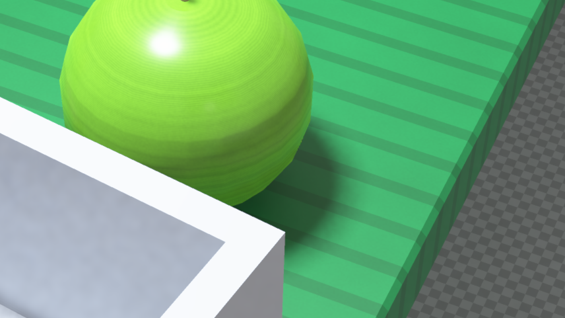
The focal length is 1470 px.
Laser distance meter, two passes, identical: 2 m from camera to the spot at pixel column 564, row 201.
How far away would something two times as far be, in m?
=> 4 m
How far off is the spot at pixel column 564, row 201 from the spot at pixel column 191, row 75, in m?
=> 1.536 m
